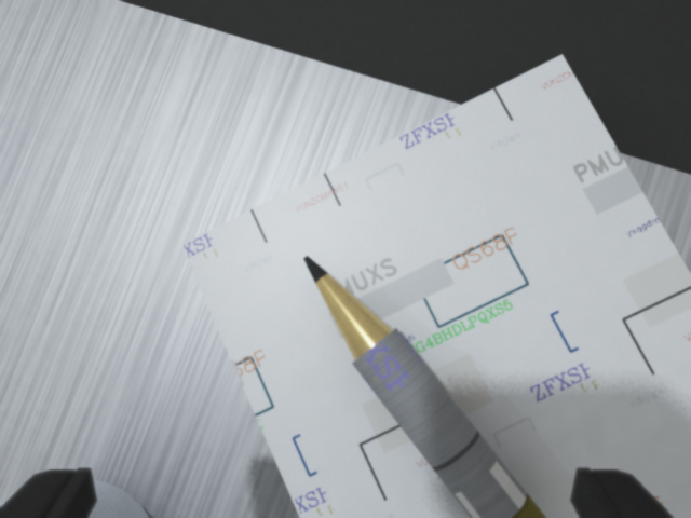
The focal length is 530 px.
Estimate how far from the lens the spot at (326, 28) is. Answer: 17.4 centimeters
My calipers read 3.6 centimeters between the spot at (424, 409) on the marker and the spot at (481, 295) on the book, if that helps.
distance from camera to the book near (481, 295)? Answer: 14.6 centimeters
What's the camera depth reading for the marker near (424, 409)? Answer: 13 centimeters
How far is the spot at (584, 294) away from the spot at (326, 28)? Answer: 11.5 centimeters
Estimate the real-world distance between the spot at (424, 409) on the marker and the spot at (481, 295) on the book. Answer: 3.6 centimeters
